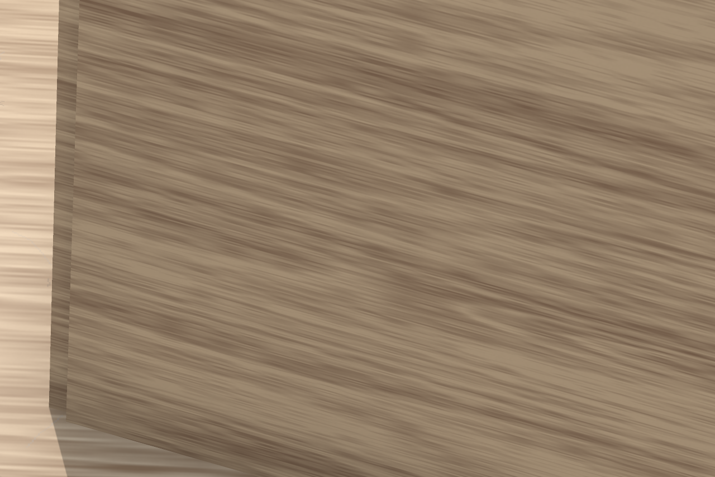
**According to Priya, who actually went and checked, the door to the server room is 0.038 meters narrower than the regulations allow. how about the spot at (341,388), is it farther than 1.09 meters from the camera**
Nope.

